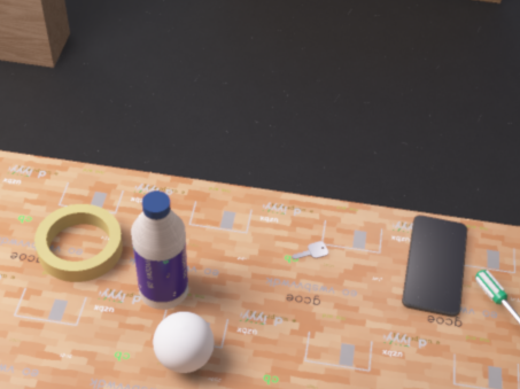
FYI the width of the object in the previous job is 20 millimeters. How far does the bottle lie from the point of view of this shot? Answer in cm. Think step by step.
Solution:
Actual size: about 5.5 cm
Edges: (135, 253), (185, 247)
Apparent size = sqrt((185 - 135)^2 + (253 - 247)^2) = 50 px
Focal length: about 860 px
Distance = focal length * actual size / apparent size = 860 * 5.5 / 50 = 94.6 cm
